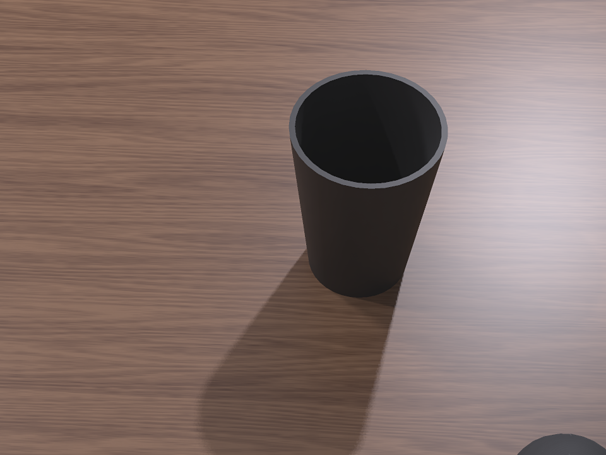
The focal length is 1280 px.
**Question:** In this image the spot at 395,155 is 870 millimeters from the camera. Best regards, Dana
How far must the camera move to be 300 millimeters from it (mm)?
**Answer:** That comes to 570 millimeters.

